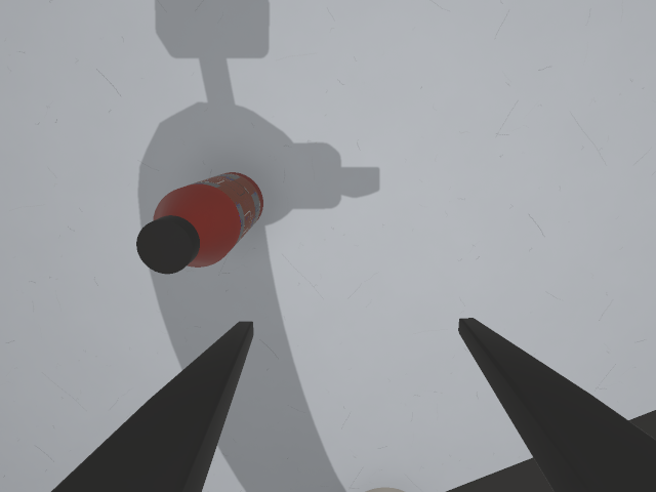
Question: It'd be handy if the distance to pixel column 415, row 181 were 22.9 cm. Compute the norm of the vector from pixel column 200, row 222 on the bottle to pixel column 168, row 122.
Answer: The distance is about 16.4 cm.

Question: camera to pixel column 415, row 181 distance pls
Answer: Its depth is about 36.7 cm.

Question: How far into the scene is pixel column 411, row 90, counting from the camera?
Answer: Its depth is about 34.8 cm.

